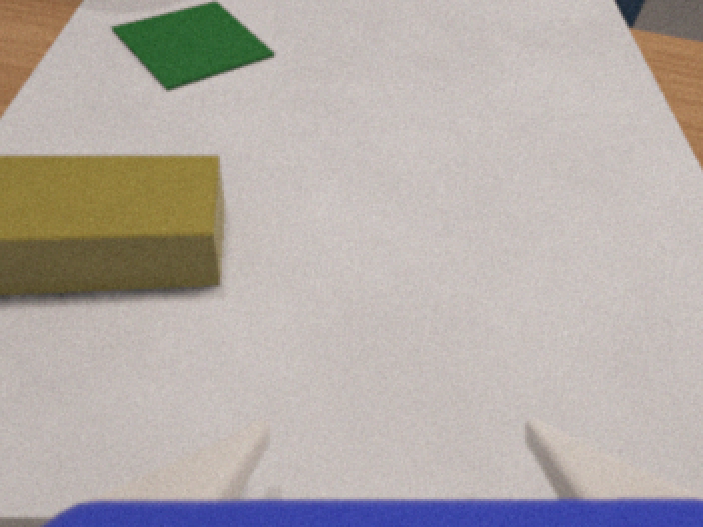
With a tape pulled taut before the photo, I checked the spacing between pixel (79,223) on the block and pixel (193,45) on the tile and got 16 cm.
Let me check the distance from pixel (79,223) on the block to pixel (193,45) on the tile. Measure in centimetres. 16 centimetres.
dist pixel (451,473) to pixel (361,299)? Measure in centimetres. 7.3 centimetres.
